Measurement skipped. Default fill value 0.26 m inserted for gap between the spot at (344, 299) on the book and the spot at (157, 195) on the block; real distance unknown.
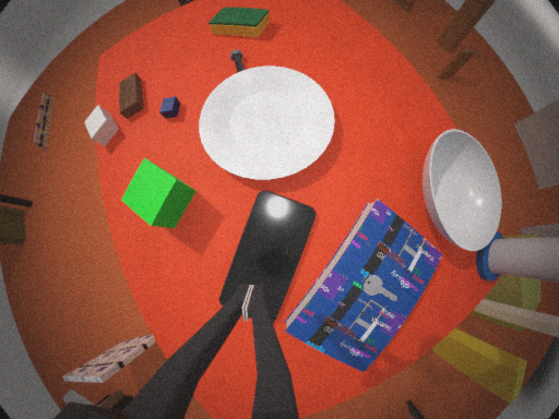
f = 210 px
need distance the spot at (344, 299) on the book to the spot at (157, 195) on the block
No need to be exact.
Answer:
0.24 m
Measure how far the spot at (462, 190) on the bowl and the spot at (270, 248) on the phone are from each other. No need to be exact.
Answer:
0.32 m
